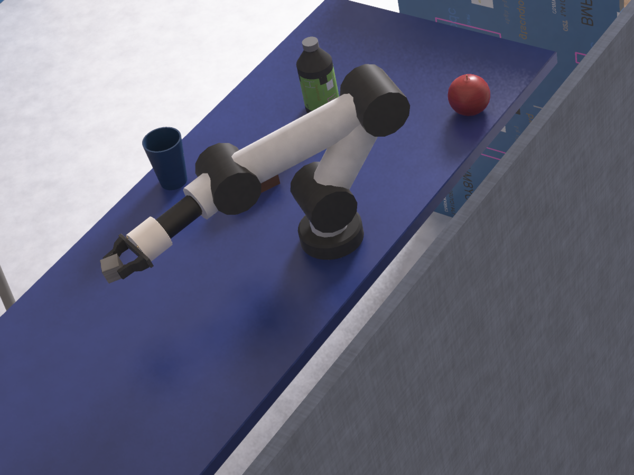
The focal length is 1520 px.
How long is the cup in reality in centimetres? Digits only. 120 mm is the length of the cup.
12
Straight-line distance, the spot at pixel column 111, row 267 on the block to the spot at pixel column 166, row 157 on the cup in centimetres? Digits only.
37
